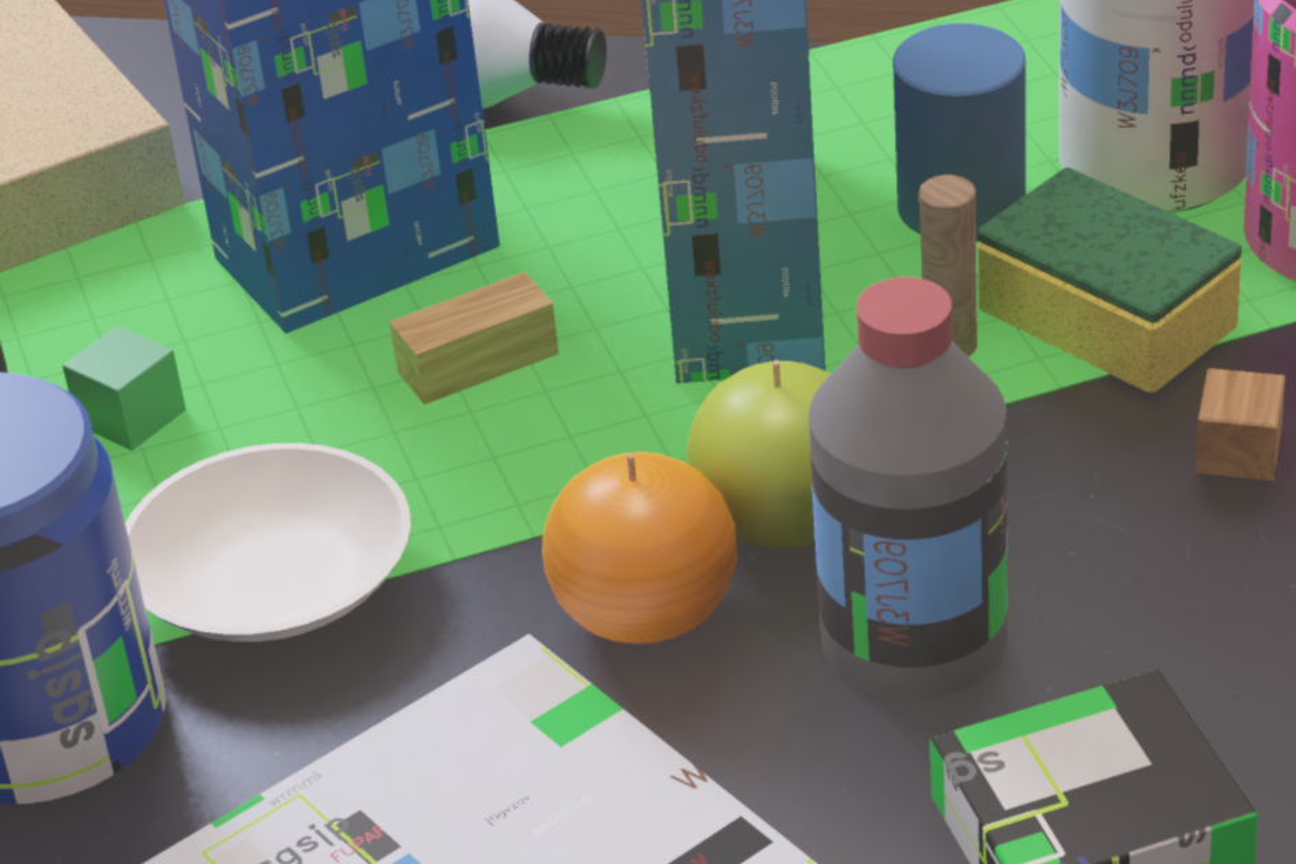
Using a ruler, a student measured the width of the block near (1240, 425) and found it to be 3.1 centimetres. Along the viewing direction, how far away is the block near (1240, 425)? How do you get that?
True span ≈ 3.1 cm (as stated)
Endpoints: (1198, 420), (1281, 428)
Span in the image = √((1281 − 1198)² + (428 − 420)²) = 83 px
Focal length ≈ 3230 px
Depth = focal length × true span / span in the image = 3230 × 3.1 / 83 = 120.6 cm
